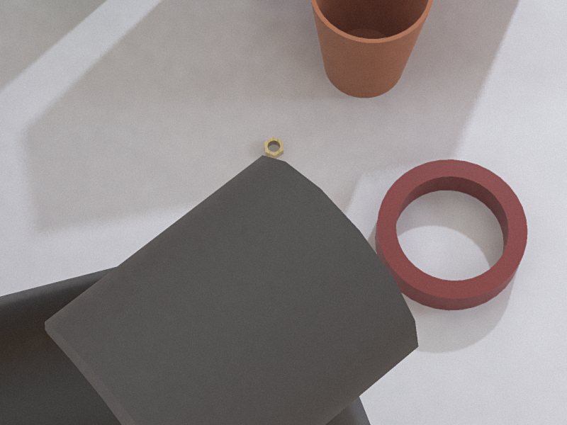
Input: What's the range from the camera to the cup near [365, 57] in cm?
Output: 96.6 cm
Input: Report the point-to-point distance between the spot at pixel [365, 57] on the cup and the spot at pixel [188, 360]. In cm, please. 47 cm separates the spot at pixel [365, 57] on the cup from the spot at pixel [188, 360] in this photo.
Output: 47 cm
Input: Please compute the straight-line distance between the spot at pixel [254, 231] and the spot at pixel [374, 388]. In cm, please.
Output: 42.5 cm
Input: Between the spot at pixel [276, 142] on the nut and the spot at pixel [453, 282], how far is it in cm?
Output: 16.5 cm
